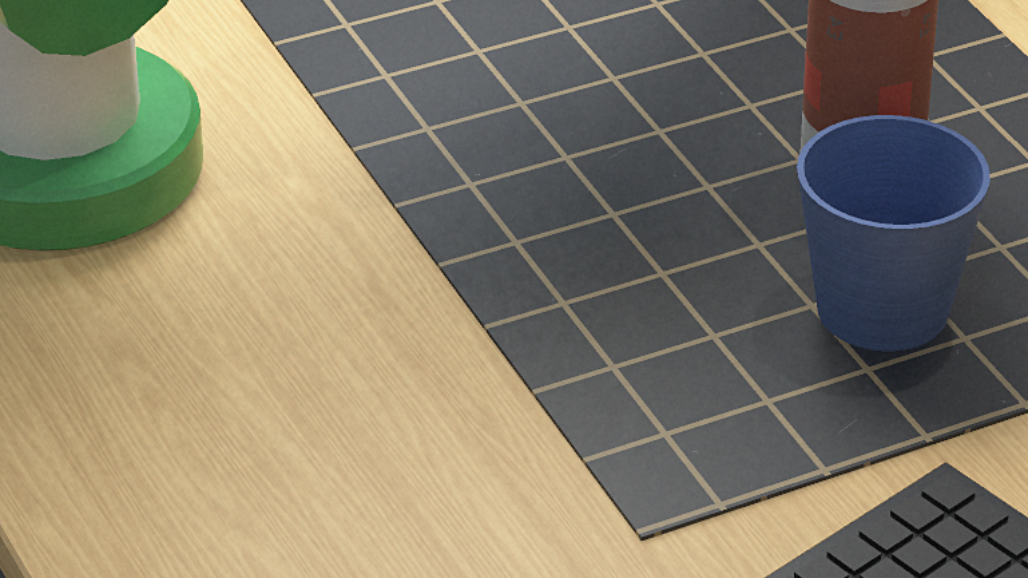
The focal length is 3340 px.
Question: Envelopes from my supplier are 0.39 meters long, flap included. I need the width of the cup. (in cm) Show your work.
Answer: Distance from the camera ≈ 147.6 cm
Endpoints: (808, 244), (977, 219)
Apparent size = √((977 − 808)² + (244 − 219)²) = 171 px
Physical size = distance from the camera × apparent size / focal length = 147.6 × 171 / 3340 = 7.6 cm
